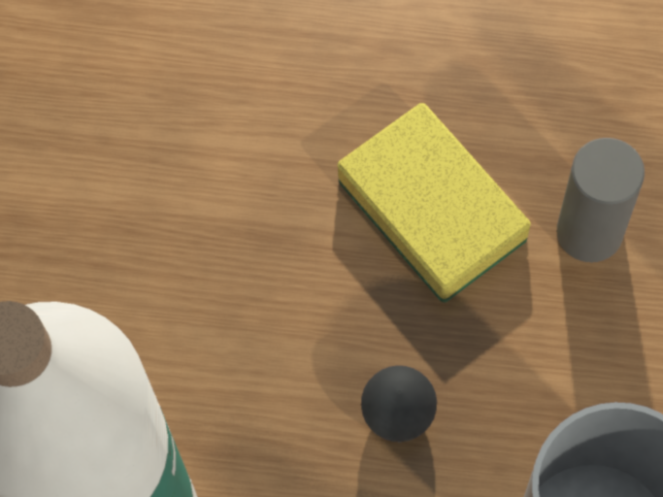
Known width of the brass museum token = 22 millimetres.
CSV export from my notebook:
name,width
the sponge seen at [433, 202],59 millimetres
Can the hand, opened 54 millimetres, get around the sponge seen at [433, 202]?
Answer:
No.
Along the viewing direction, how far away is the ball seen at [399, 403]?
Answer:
782 millimetres.
